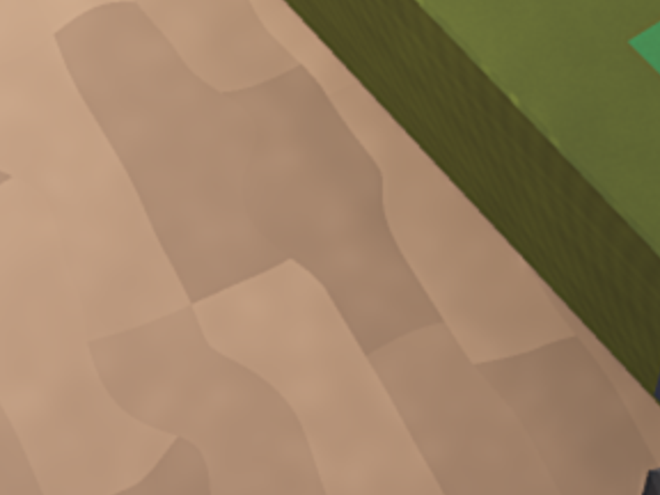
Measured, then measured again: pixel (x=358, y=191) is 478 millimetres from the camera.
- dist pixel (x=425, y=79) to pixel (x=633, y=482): 65 millimetres
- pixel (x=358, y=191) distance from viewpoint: 478 millimetres
